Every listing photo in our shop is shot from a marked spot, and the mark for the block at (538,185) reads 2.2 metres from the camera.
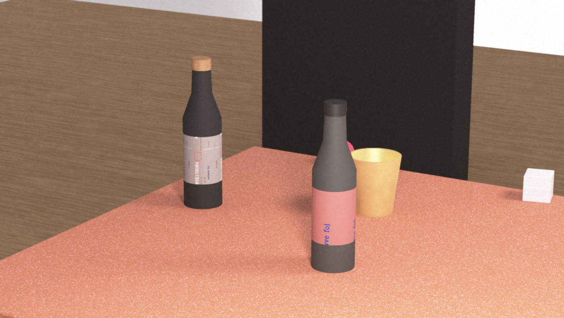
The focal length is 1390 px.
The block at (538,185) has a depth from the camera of 2.2 metres.
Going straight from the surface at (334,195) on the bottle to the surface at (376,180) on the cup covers 0.25 metres.
